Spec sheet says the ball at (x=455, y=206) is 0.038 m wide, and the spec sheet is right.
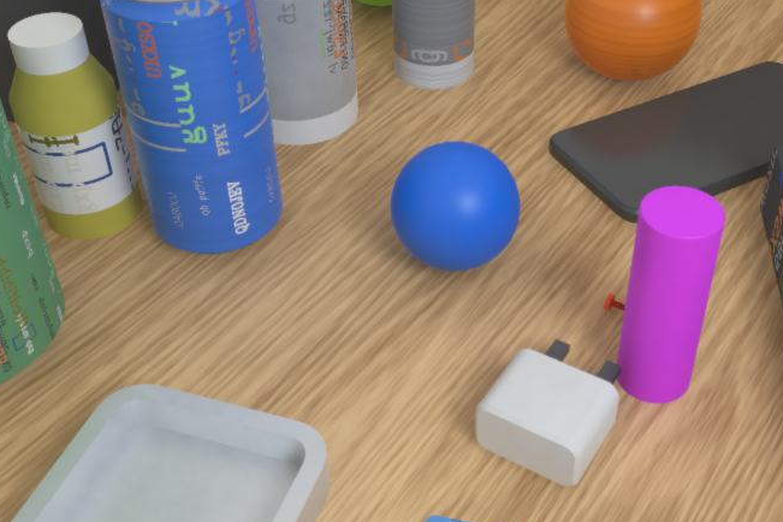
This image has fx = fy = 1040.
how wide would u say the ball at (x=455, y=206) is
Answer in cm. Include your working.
Actual span = 3.8 cm (given)
There's nothing to calculate: the width is 3.8 cm.
